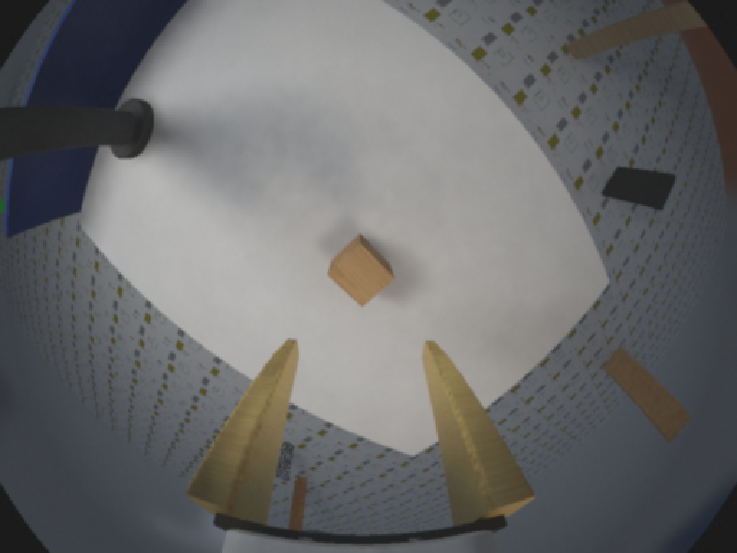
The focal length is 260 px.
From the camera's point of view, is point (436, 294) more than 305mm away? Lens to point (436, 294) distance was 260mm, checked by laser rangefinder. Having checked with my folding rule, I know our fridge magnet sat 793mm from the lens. no
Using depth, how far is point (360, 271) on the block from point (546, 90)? 1196mm
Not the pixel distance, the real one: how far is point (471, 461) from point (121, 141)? 351mm
